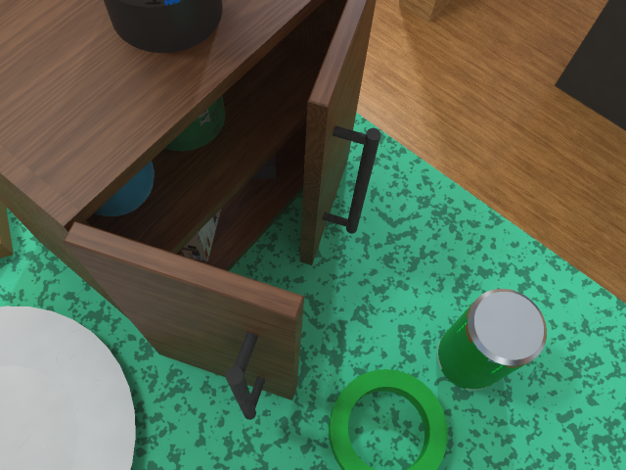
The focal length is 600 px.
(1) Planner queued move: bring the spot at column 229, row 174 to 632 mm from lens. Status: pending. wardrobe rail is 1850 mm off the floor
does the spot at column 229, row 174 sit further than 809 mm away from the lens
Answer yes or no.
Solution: no
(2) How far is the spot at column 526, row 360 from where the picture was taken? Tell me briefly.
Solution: 485 mm or so.
